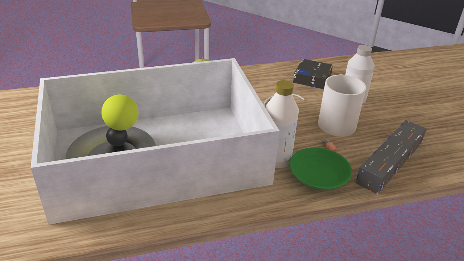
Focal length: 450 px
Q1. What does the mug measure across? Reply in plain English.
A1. I'd say 78 millimeters.

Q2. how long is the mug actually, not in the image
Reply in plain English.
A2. About 128 millimeters.

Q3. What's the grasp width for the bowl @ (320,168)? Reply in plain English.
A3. About 111 millimeters.

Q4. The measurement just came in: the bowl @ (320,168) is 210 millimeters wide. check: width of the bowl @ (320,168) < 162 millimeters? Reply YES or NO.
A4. NO

